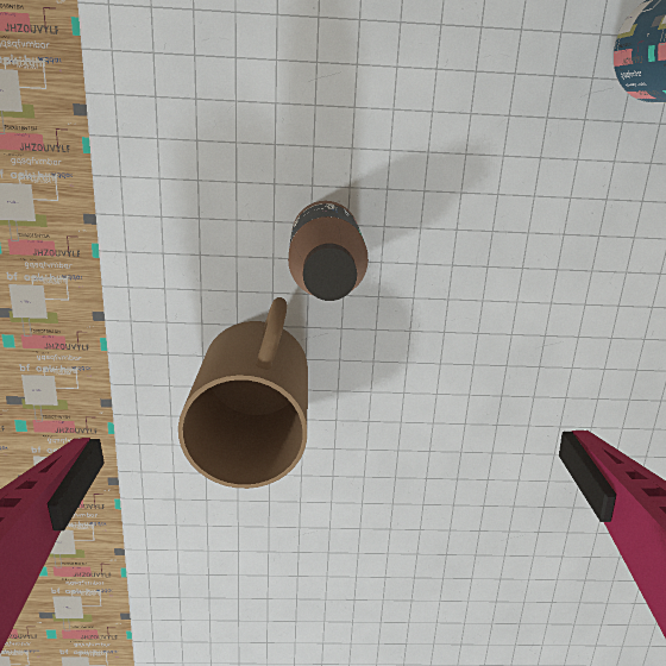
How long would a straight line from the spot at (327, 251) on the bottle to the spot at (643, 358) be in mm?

~301 mm

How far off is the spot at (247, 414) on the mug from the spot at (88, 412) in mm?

~999 mm

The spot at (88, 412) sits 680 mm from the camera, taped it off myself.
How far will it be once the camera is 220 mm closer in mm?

460 mm

